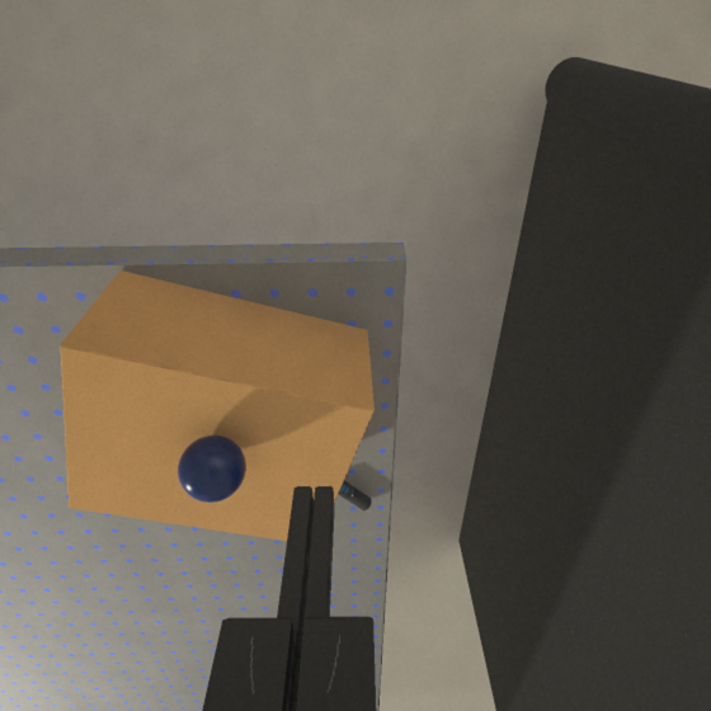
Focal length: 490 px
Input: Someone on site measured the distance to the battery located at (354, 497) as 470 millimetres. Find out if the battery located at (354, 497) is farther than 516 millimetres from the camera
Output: no
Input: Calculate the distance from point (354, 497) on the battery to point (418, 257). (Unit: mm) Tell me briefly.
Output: Between point (354, 497) on the battery and point (418, 257), the distance is 751 millimetres.
